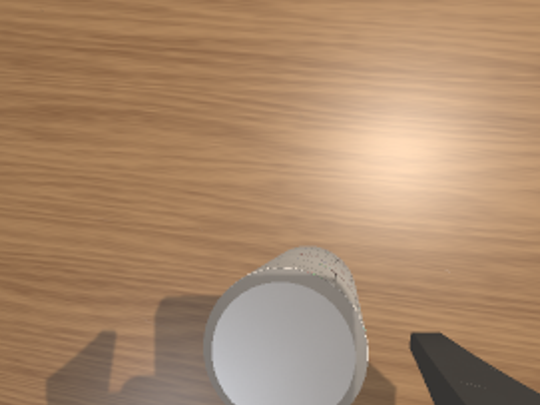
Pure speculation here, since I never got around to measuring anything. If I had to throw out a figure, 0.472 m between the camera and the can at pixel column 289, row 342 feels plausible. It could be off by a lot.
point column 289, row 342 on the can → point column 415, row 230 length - 0.149 m
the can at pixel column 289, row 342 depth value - 0.152 m
